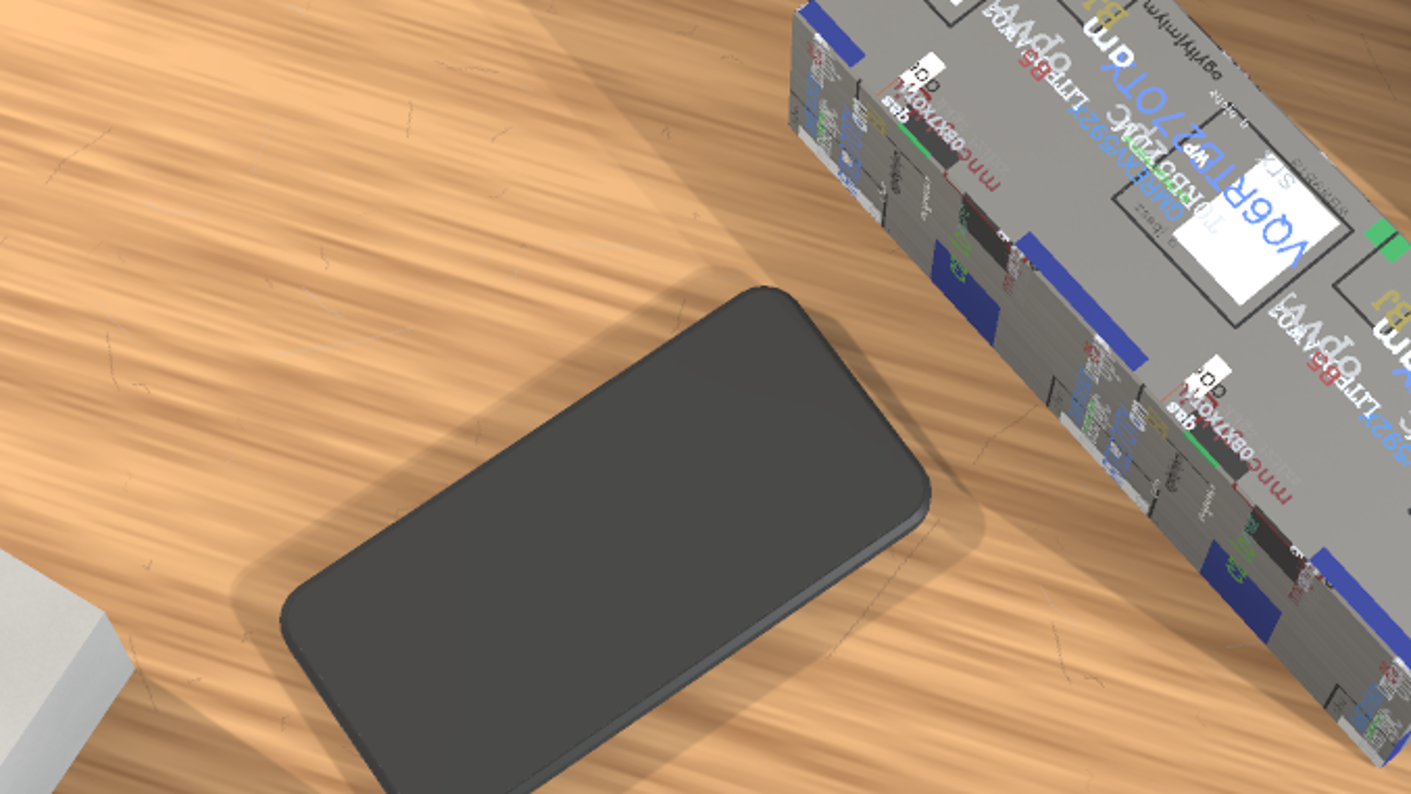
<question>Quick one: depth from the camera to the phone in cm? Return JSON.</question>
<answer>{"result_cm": 89.6}</answer>
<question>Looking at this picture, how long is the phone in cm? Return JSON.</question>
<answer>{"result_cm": 14.2}</answer>
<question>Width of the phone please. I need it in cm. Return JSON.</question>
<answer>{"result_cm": 6.9}</answer>
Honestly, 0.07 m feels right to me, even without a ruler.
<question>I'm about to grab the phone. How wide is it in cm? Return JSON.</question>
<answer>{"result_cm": 6.9}</answer>
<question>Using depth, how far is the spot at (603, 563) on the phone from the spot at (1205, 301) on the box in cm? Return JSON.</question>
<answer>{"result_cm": 15.1}</answer>
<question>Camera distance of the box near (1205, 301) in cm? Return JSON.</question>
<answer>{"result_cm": 85.5}</answer>
